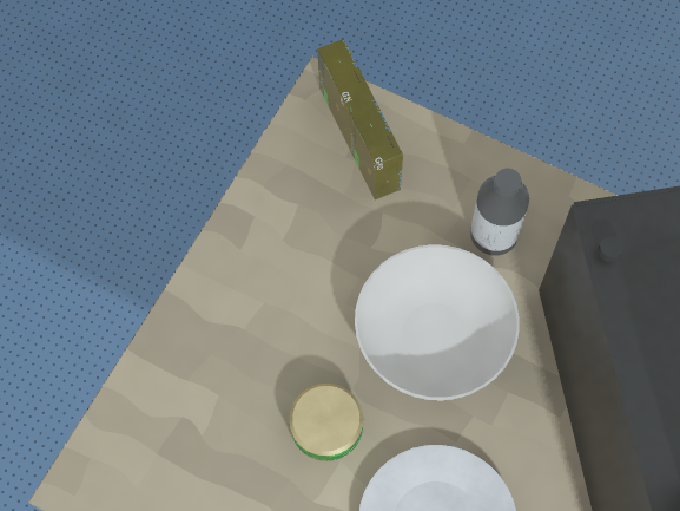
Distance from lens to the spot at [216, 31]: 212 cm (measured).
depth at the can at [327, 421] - 116 cm
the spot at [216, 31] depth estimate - 212 cm
